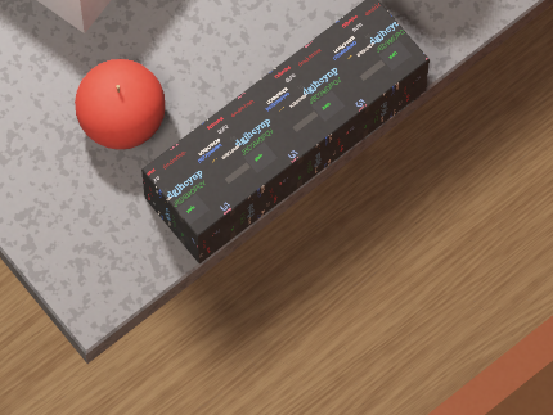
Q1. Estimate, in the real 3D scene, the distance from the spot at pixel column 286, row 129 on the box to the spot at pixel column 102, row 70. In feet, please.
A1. 0.5 feet.

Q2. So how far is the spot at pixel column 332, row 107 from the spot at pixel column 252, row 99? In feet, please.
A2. 0.2 feet.

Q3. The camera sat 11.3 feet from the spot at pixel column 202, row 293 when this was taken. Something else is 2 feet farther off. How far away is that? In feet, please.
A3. 13.3 feet.

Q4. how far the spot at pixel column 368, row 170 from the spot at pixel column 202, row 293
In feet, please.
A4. 0.6 feet.

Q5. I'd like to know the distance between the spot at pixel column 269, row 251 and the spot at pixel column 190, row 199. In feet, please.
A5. 2.4 feet.

